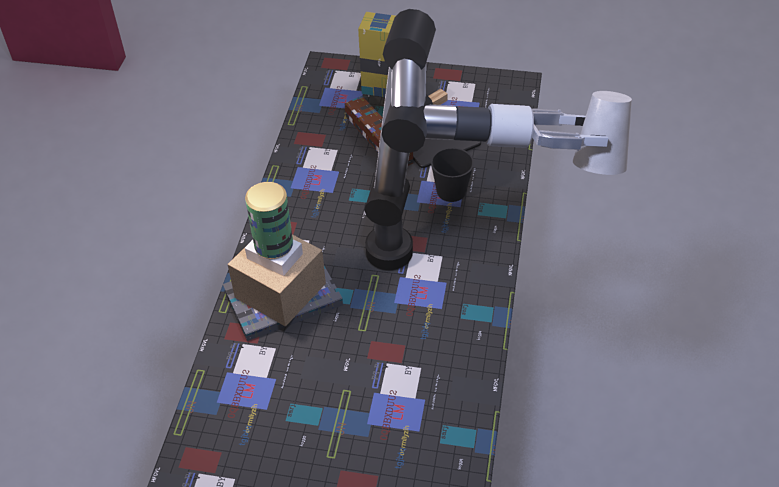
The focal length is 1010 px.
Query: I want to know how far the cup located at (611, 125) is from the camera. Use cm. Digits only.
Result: 151
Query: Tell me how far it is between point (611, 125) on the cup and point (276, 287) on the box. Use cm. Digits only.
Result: 60
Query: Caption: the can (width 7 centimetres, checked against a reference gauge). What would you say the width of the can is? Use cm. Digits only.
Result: 7
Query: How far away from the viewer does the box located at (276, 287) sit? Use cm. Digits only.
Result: 182
